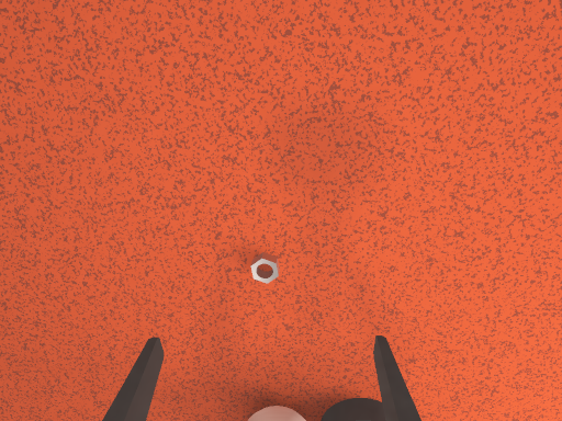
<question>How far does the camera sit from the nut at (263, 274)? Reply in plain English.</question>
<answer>It's roughly 24.8 centimetres from the lens.</answer>
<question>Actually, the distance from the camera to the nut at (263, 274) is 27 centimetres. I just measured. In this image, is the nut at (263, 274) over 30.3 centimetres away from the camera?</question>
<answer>No.</answer>
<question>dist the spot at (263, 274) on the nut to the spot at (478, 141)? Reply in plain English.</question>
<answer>I get 16 centimetres.</answer>
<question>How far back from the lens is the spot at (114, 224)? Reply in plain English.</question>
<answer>26.8 centimetres.</answer>
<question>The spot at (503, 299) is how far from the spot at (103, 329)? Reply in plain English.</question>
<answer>Straight line: 29.7 centimetres.</answer>
